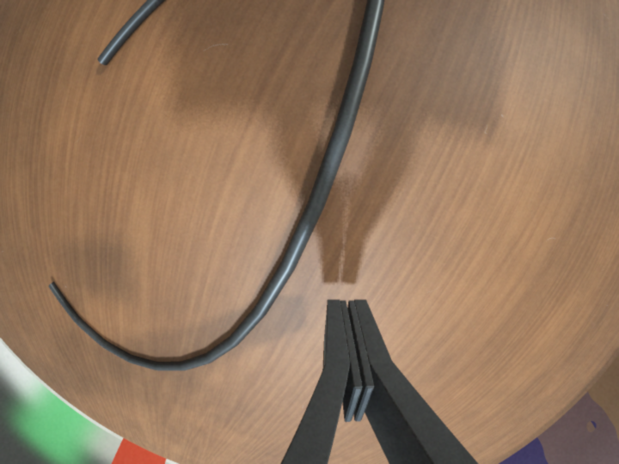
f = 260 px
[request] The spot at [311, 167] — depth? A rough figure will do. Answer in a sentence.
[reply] Seen from the camera, the spot at [311, 167] lies at a depth of 9 cm.
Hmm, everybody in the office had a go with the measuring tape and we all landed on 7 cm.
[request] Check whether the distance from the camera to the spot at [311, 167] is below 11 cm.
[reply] yep
